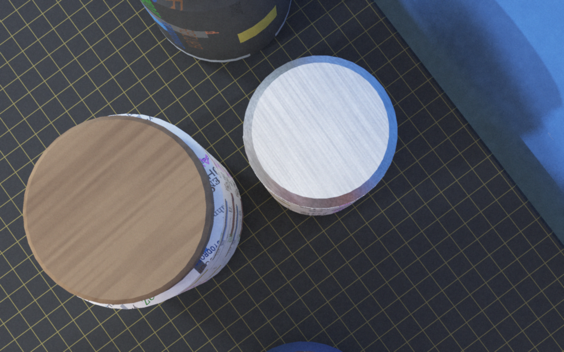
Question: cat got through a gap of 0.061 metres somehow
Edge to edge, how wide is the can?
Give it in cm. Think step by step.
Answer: Distance: about 34.5 cm
Opposite edges: (259, 179), (380, 85)
Apparent size = sqrt((380 - 259)^2 + (179 - 85)^2) = 153 px
Focal length: about 810 px
True size = distance * apparent size / focal length = 34.5 * 153 / 810 = 6.5 cm
